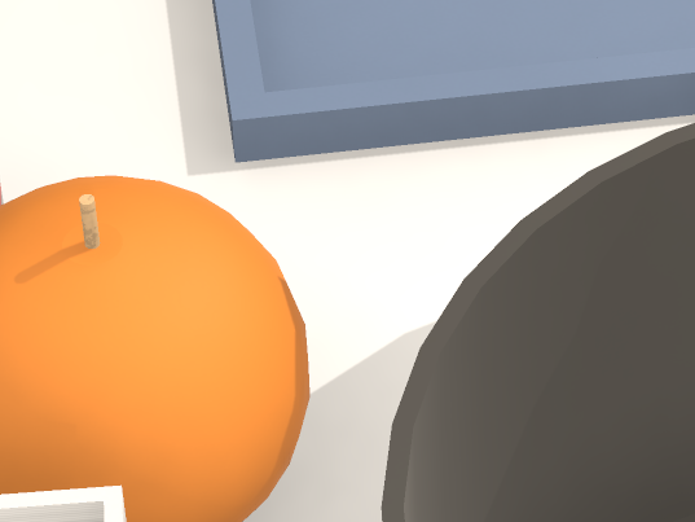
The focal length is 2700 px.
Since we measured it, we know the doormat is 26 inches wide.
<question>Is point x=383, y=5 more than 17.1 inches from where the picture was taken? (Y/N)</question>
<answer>Y</answer>
